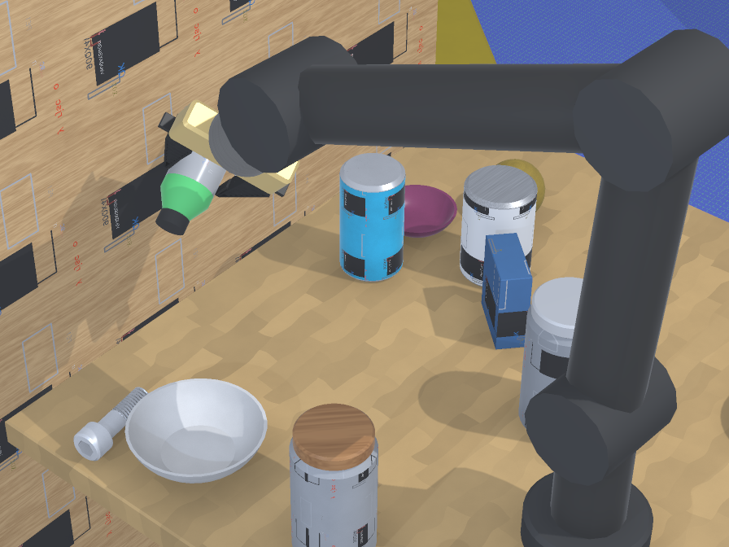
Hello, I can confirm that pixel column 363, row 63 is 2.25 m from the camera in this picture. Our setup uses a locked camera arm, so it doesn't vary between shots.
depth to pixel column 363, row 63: 2.25 m
